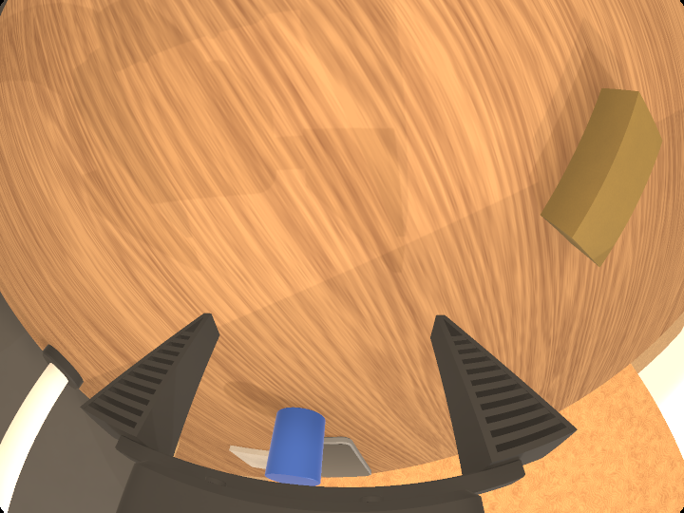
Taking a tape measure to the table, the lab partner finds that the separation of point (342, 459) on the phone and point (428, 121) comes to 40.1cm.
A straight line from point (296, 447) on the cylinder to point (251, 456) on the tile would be 22.3cm long.
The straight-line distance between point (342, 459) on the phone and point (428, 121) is 40.1cm.
